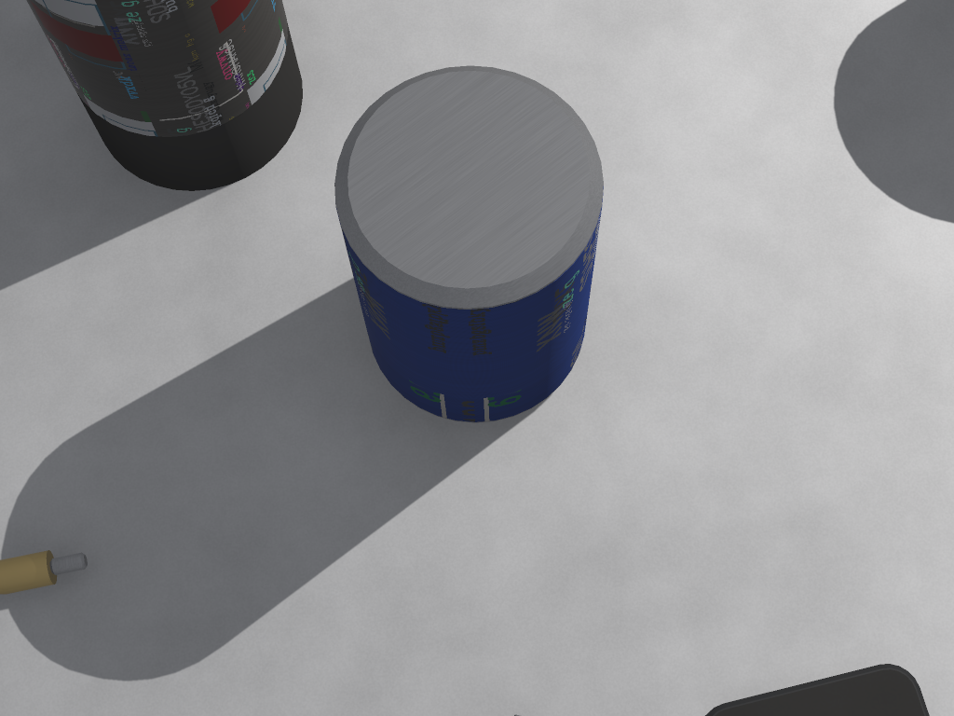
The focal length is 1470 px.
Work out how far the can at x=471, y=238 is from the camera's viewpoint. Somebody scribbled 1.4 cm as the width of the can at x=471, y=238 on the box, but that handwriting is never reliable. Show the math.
Physical size ≈ 7.1 cm
Edge pixels: (353, 273), (601, 211)
Apparent size = sqrt((601 - 353)^2 + (273 - 211)^2) = 256 px
Distance from the camera = focal length * physical size / apparent size = 1470 * 7.1 / 256 = 40.8 cm
